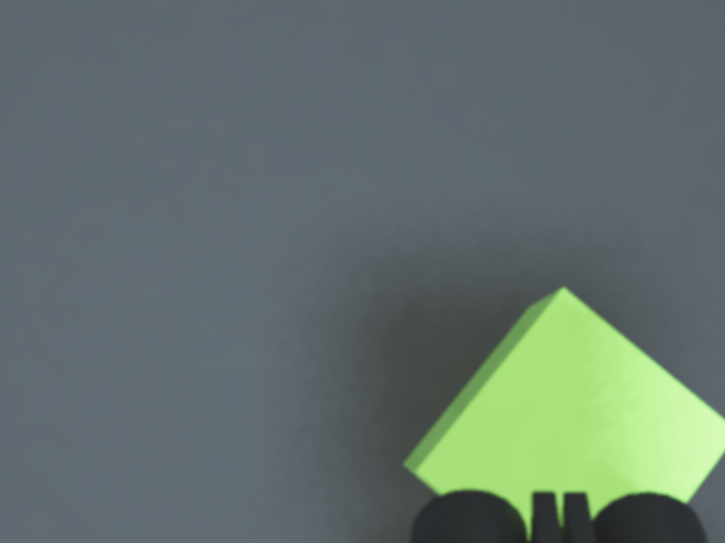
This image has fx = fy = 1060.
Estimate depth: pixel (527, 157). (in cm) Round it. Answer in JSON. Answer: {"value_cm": 18}
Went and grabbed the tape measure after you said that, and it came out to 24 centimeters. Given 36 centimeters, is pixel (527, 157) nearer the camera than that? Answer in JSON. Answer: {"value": true}
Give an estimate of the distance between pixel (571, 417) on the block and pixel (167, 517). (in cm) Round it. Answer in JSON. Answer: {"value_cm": 9}
